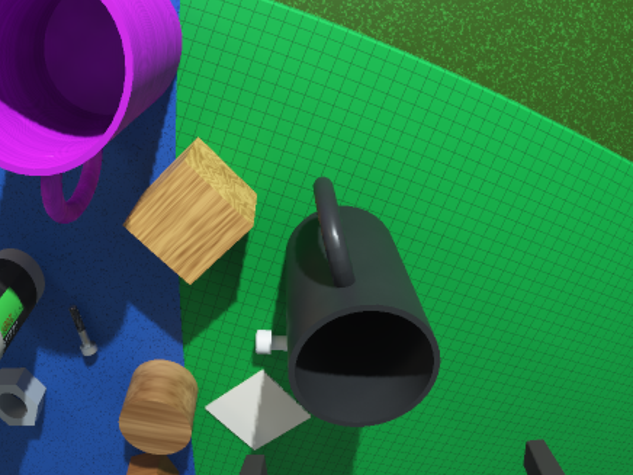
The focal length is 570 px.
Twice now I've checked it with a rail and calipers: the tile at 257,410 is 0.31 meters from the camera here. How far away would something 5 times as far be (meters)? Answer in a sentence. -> Going by the figure you gave, it's 1.55 meters.
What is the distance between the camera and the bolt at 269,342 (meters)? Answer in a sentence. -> The camera is 0.28 meters from the bolt at 269,342.
